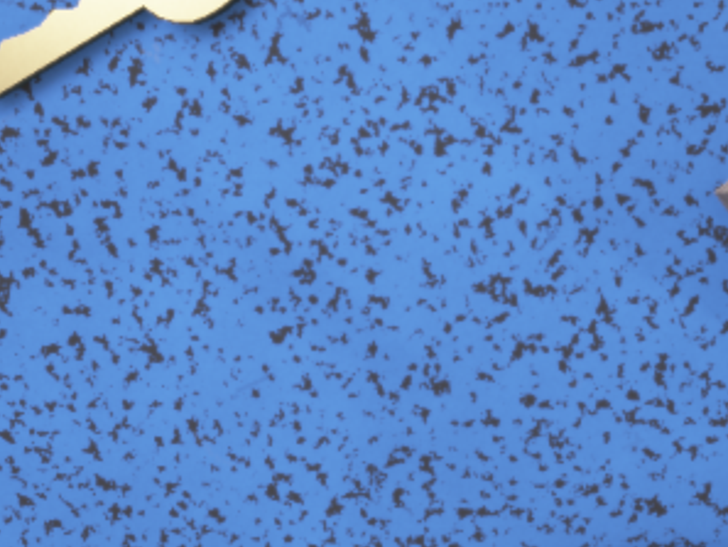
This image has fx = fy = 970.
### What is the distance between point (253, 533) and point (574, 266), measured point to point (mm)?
Approximately 77 millimetres.

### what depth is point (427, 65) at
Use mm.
Approximately 169 millimetres.

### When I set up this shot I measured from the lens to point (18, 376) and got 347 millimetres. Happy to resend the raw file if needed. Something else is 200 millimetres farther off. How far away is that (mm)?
547 millimetres.

